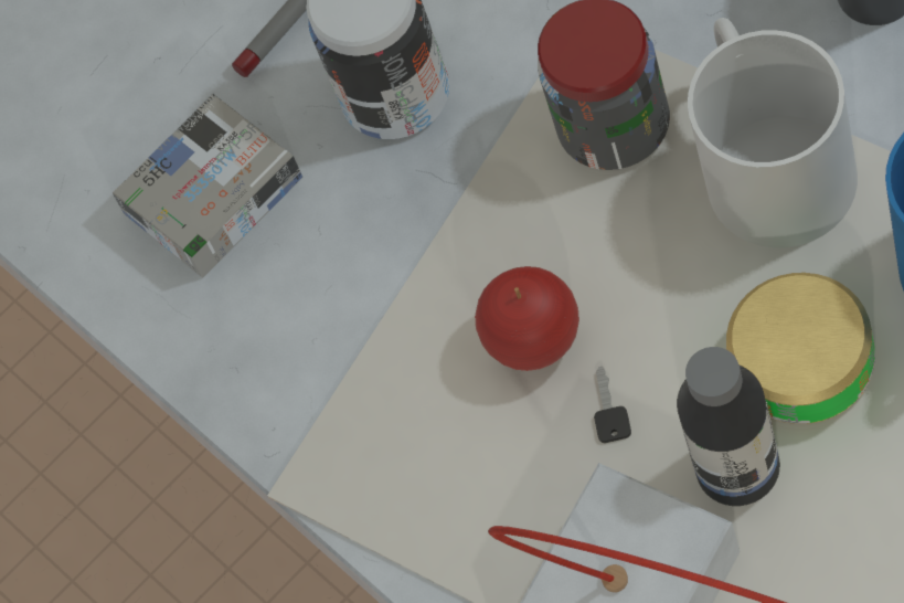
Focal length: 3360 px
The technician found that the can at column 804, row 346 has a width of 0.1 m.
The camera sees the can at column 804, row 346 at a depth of 2.59 m.
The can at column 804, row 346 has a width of 0.1 m.
